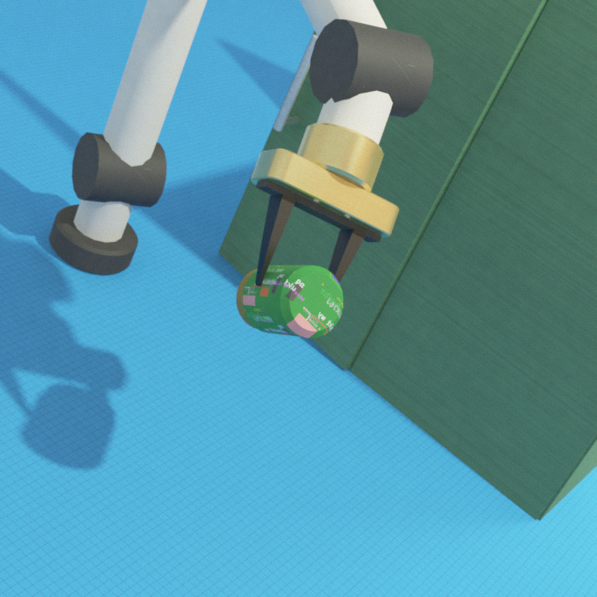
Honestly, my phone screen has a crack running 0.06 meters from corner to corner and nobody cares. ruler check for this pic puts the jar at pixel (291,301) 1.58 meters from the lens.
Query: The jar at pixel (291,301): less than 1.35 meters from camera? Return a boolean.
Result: False
